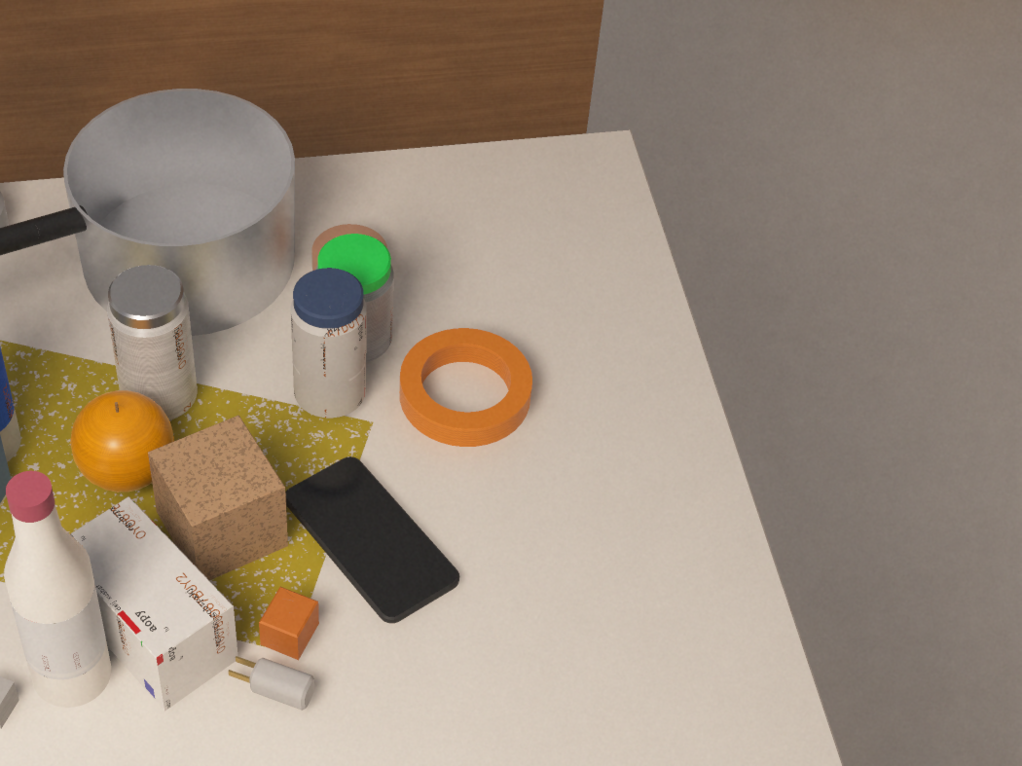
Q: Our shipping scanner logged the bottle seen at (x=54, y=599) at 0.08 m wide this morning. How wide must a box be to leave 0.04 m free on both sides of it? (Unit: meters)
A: 0.16 m
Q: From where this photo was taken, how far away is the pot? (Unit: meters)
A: 2.31 m
